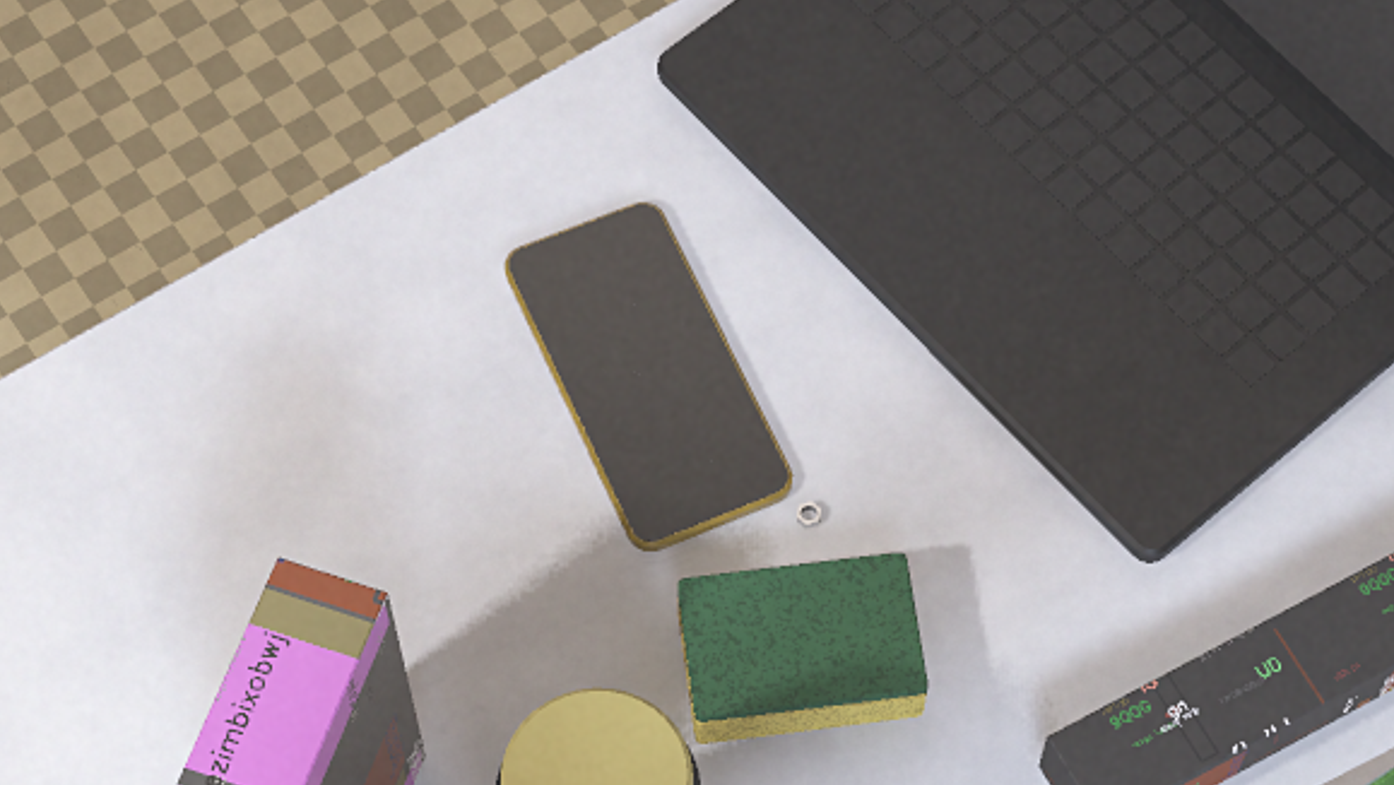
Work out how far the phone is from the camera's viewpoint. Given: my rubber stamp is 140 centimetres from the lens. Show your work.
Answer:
Actual size ≈ 7.5 cm
Edges: (568, 412), (725, 338)
Size in pixels = √((725 − 568)² + (412 − 338)²) = 174 px
Focal length ≈ 3220 px
Depth = focal length × actual size ÷ size in pixels = 3220 × 7.5 ÷ 174 = 138.8 cm
